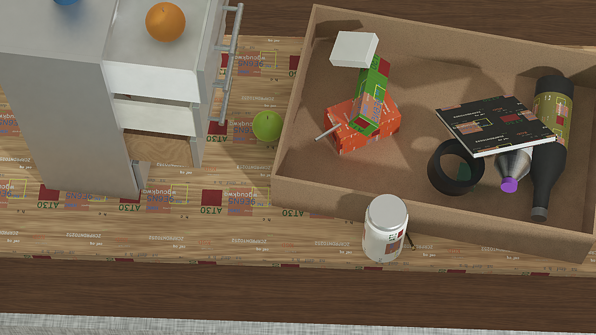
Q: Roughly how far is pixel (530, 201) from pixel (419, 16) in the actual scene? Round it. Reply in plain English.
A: Measured point to point, pixel (530, 201) and pixel (419, 16) are 1.4m apart.
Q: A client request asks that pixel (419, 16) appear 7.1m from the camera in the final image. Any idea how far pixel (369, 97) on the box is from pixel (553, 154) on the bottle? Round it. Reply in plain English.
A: The 3D distance between pixel (369, 97) on the box and pixel (553, 154) on the bottle comes to 0.4m.
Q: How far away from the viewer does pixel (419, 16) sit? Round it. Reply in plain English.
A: Relative to the camera, pixel (419, 16) sits at a depth of 3.5m.
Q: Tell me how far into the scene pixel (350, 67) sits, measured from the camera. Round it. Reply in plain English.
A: The z-distance from the camera to pixel (350, 67) is 2.3m.
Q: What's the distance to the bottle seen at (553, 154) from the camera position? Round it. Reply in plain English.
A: Measured from the camera, the bottle seen at (553, 154) is 2.2m away.
